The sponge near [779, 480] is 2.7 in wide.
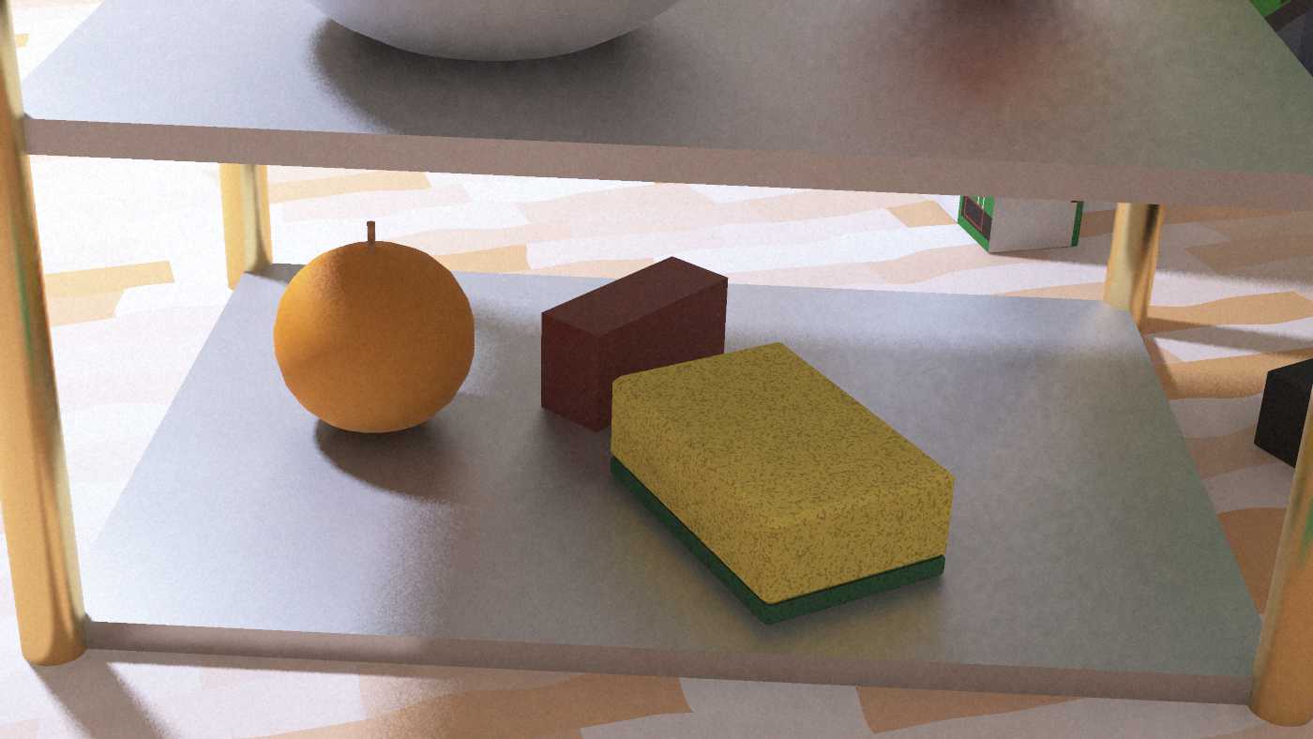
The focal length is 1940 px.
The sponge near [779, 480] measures 2.7 in across.
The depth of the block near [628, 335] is 24.5 in.
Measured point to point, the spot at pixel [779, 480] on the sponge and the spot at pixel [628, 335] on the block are 4.2 in apart.
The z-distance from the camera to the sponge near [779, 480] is 21.1 in.
